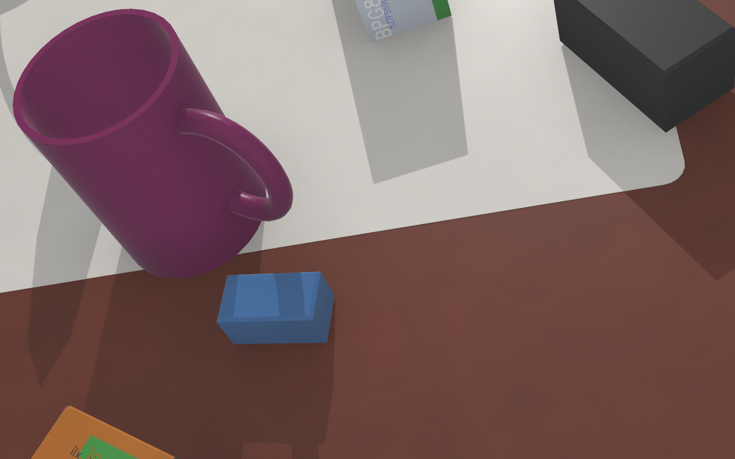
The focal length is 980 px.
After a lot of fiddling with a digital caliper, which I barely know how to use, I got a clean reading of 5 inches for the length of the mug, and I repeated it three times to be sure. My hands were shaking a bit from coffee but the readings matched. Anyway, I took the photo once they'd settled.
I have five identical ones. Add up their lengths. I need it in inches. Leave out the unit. 25
